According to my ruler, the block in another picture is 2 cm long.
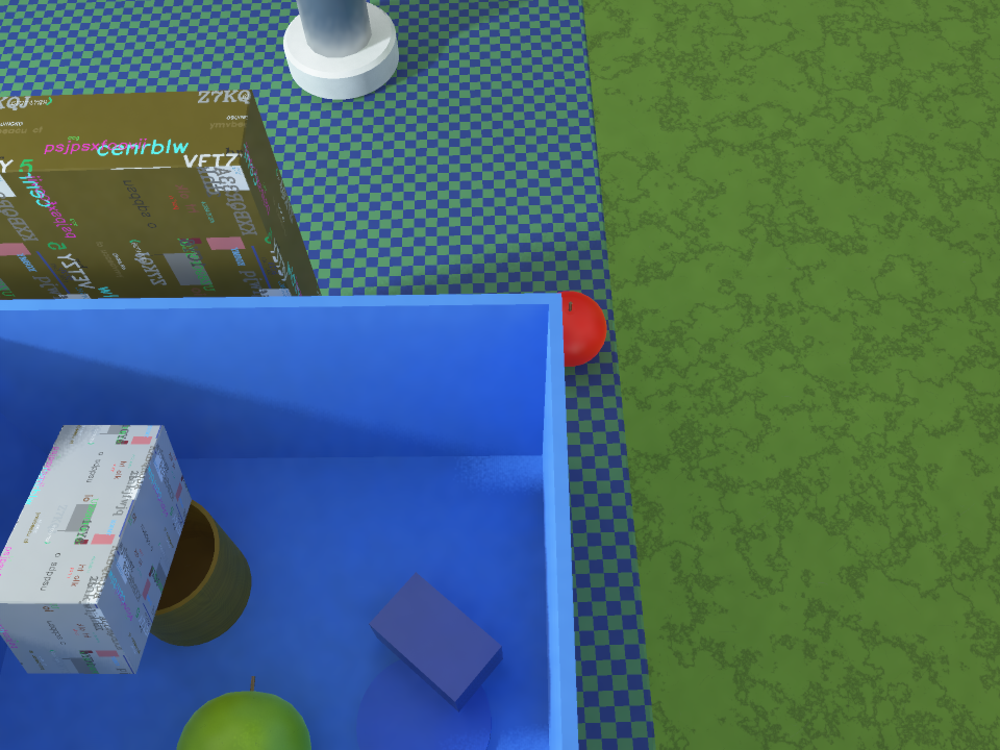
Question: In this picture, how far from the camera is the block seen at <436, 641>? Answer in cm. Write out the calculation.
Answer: True span: about 8.2 cm
Edge pixels: (391, 598), (483, 681)
Apparent span = sqrt((483 - 391)^2 + (681 - 598)^2) = 124 px
Focal length: about 950 px
Depth = focal length * true span / apparent span = 950 * 8.2 / 124 = 62.8 cm
